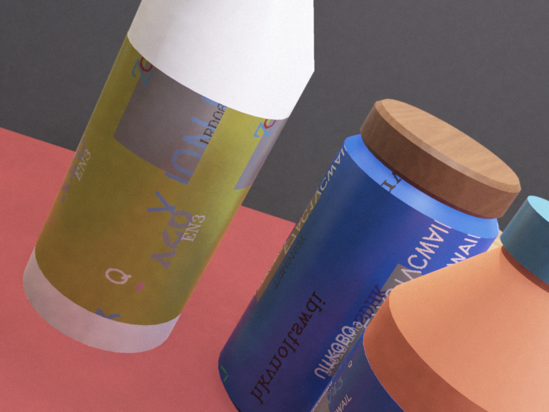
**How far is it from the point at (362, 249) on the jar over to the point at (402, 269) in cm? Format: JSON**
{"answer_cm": 1.5}

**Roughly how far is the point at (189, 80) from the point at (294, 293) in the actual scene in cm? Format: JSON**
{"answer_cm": 8.8}

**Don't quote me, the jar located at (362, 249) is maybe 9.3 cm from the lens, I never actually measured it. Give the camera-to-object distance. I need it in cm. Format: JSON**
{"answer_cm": 26.3}

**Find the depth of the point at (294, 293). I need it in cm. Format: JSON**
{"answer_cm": 28.1}

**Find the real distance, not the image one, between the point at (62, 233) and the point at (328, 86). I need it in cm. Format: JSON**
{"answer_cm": 53}

